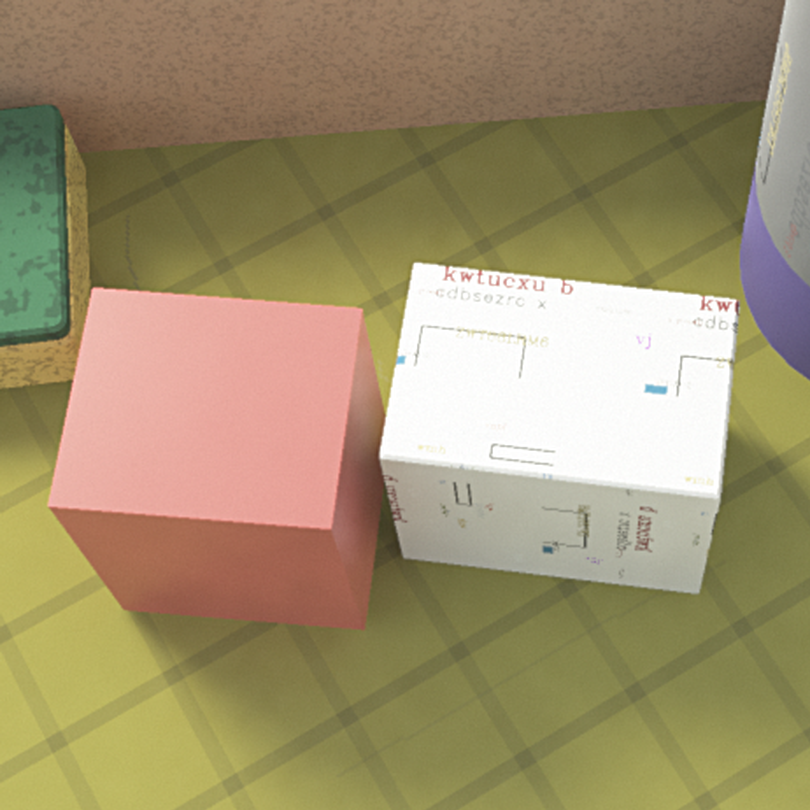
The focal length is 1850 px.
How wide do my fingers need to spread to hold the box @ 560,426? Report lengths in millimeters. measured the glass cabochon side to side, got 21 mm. 66
